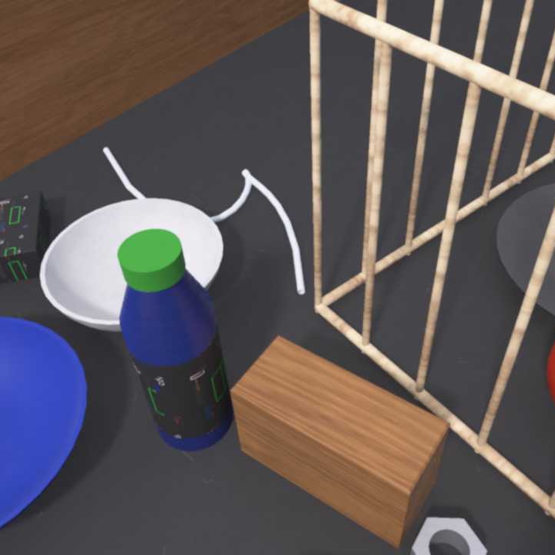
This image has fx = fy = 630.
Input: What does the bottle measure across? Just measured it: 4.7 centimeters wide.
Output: The stated value is 4.7 centimeters.
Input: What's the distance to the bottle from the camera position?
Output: The depth is 31 centimeters.
